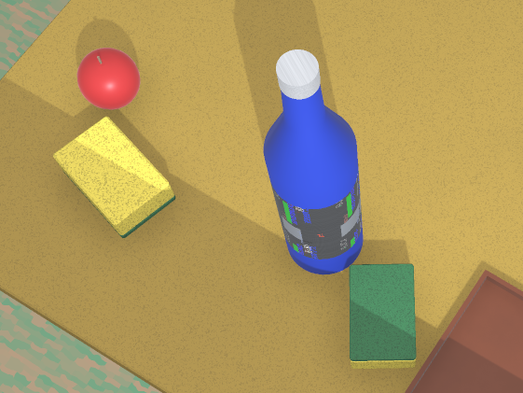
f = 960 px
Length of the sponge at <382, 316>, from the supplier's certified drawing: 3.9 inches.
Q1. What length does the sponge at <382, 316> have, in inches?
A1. It's 3.9 inches long.

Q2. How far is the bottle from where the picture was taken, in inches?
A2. The depth is 29.8 inches.

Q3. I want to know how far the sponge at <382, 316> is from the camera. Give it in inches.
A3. The camera is 35.3 inches from the sponge at <382, 316>.

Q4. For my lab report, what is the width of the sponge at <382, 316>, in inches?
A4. 2.4 inches wide.

